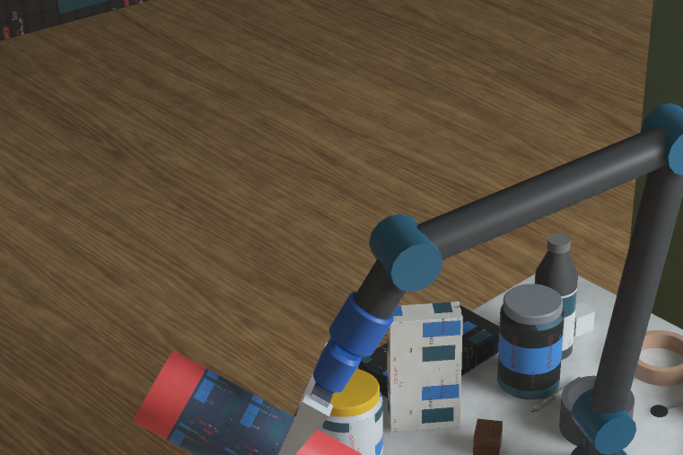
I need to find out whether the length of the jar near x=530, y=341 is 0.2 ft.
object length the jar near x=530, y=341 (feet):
0.5
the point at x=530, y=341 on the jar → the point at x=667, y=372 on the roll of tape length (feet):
0.7
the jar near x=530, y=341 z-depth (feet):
6.7
